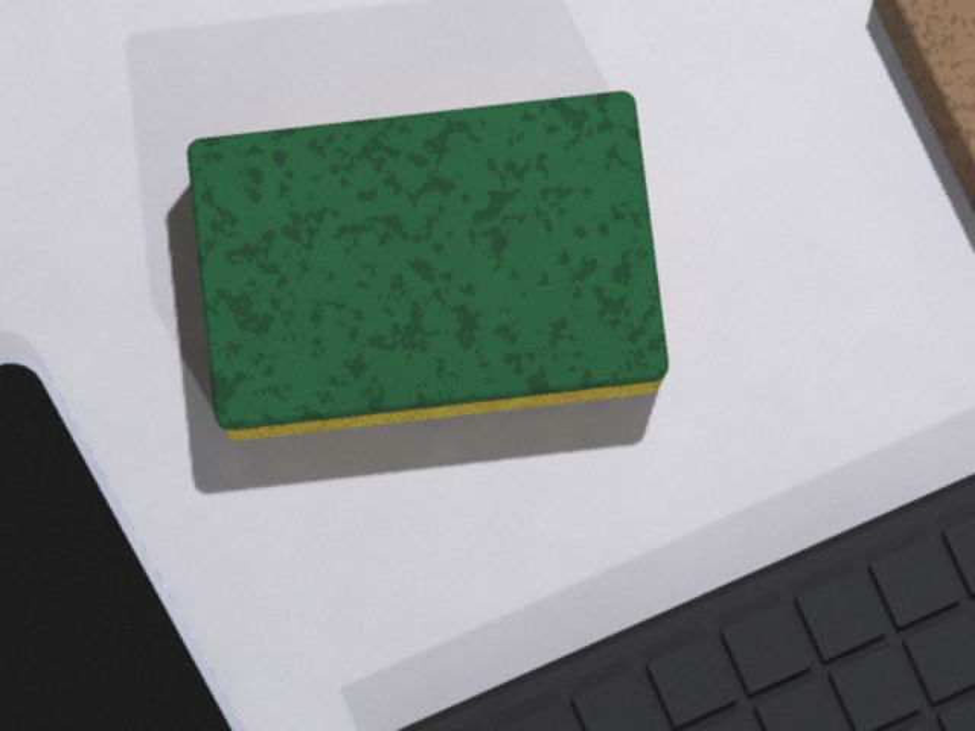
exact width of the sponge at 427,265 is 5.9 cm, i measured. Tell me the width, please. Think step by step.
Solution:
Physical size ≈ 5.9 cm (as stated)
There's nothing to calculate: the width is 5.9 cm.
